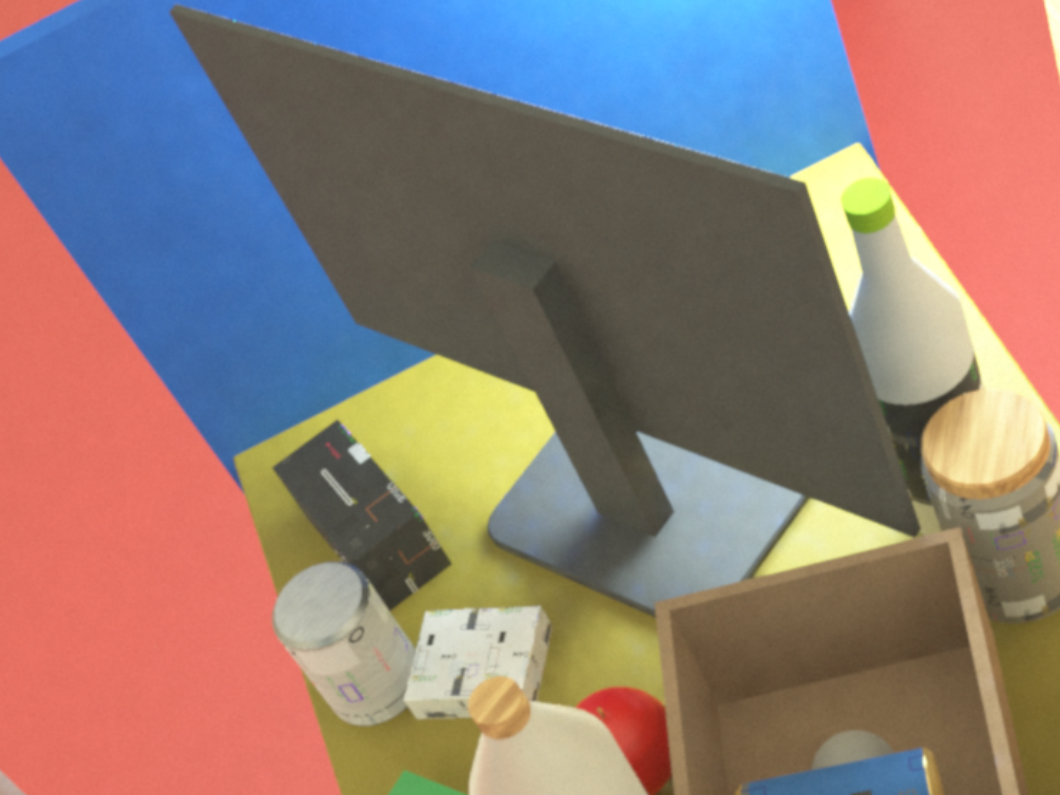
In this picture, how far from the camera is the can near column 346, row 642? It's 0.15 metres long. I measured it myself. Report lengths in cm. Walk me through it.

Actual size ≈ 15.0 cm (given)
Edges: (297, 574), (400, 712)
Size in the image = √((400 − 297)² + (712 − 574)²) = 172 px
Focal length ≈ 2150 px
Depth = focal length × actual size / size in the image = 2150 × 15.0 / 172 = 187.5 cm
